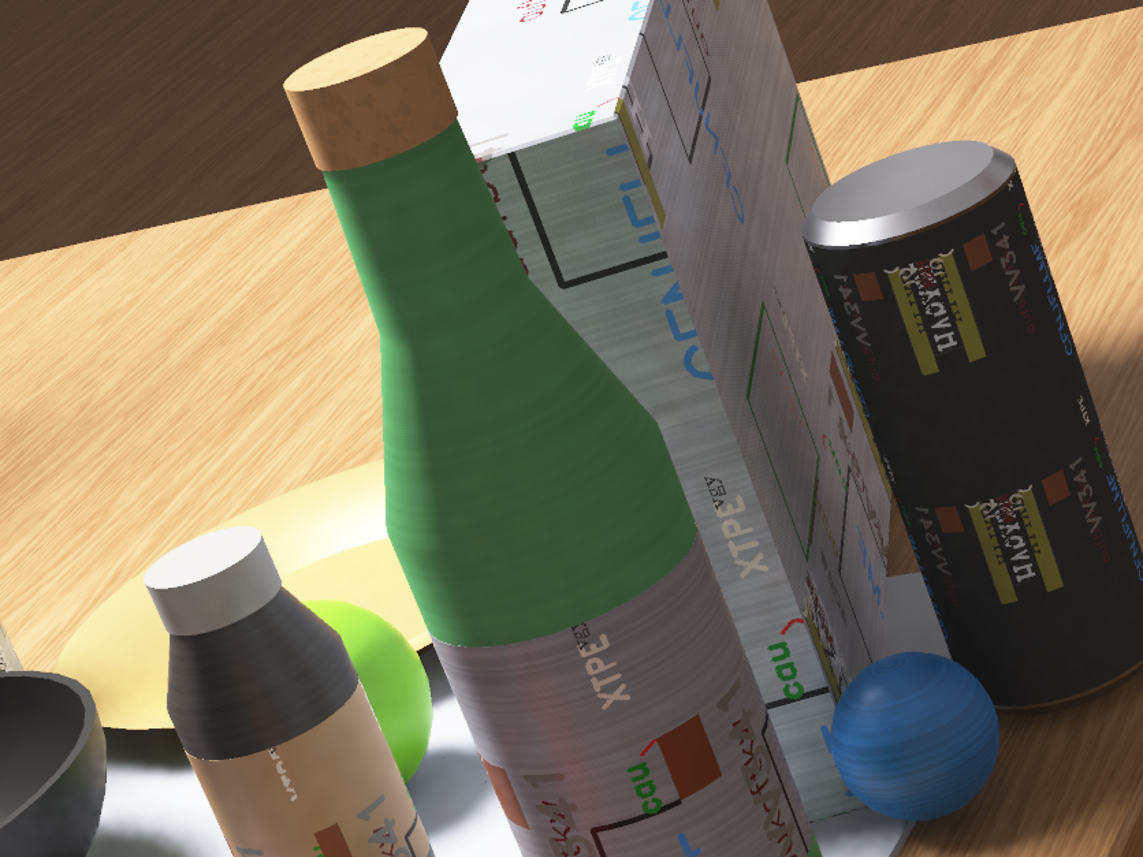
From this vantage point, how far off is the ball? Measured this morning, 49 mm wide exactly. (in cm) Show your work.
True size = 4.9 cm, as given
Edge pixels: (840, 699), (989, 773)
Size in pixels = √((989 − 840)² + (773 − 699)²) = 166 px
Focal length ≈ 3570 px
Distance = focal length × true size ÷ size in pixels = 3570 × 4.9 ÷ 166 = 105.4 cm
